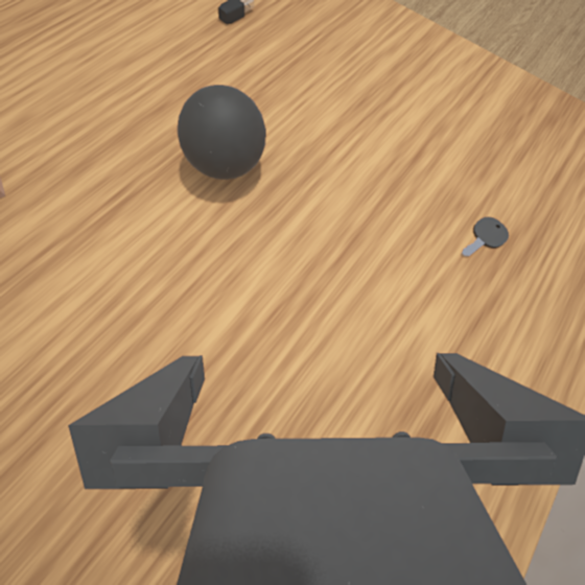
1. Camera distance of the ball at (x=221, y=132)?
0.262m
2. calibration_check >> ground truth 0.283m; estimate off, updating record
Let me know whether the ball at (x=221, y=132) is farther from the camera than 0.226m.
yes
